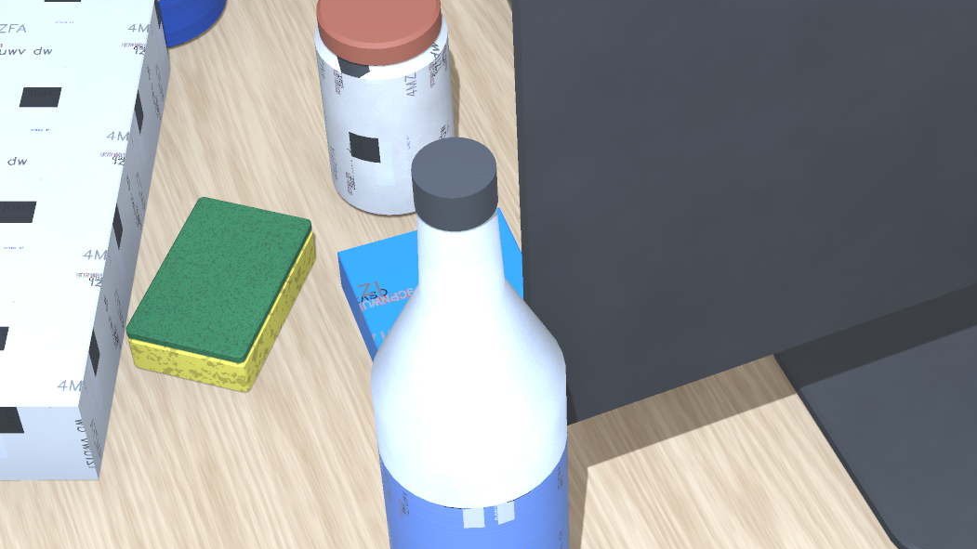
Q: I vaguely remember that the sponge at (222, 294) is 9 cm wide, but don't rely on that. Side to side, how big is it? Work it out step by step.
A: Distance: about 113.4 cm
Endpoints: (162, 263), (283, 323)
Span in the image = sqrt((283 - 162)^2 + (323 - 263)^2) = 135 px
Focal length: about 2280 px
Real span = distance * span in the image / focal length = 113.4 * 135 / 2280 = 6.7 cm
